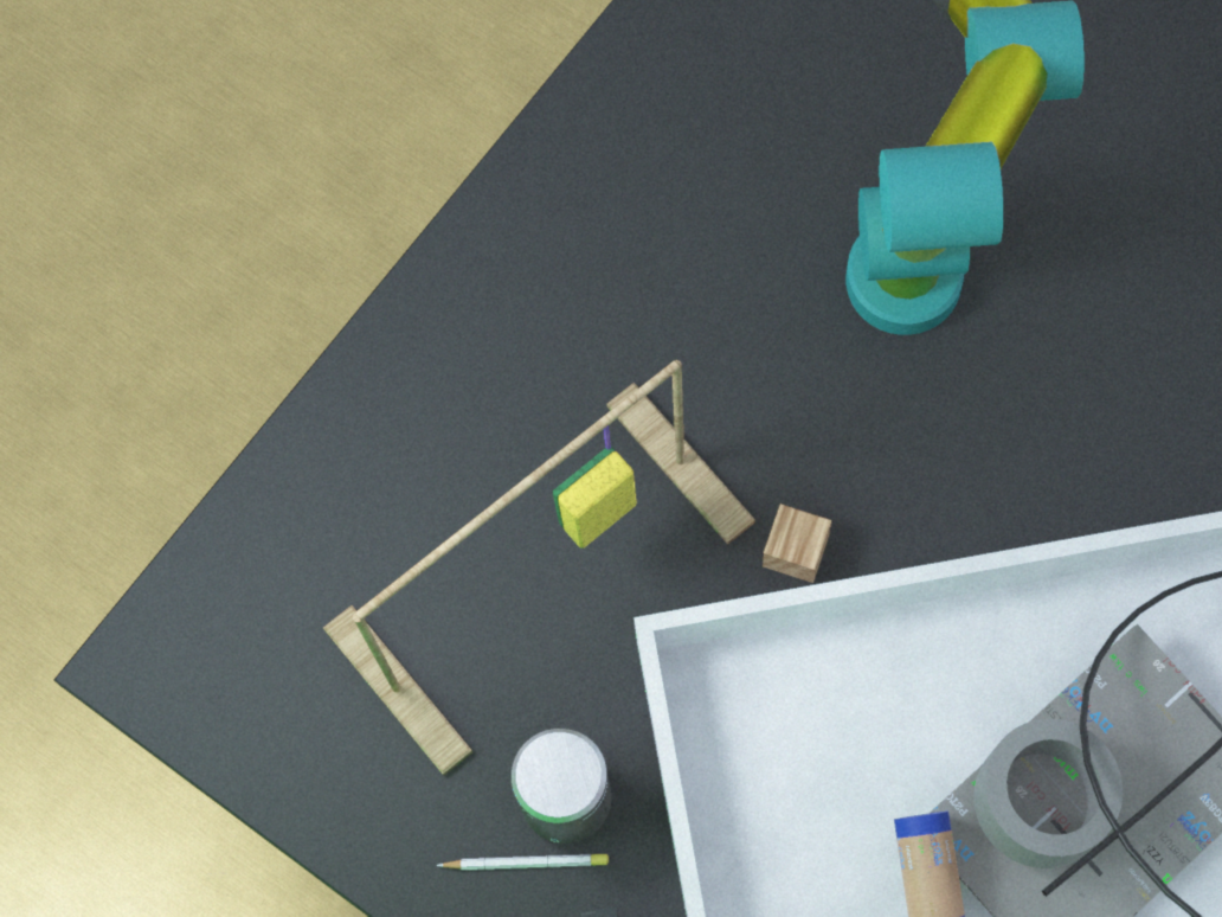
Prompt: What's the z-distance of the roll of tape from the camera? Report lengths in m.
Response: 1.98 metres

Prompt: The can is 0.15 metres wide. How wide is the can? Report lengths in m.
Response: 0.15 metres

